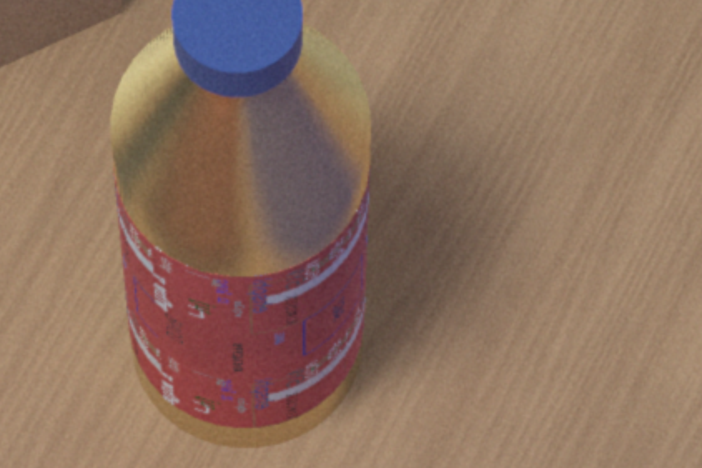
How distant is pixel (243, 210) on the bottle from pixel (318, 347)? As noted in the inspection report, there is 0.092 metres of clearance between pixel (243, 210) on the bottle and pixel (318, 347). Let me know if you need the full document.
0.092 metres

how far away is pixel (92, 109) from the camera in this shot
roughly 1.162 metres

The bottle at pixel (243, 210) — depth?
roughly 0.989 metres

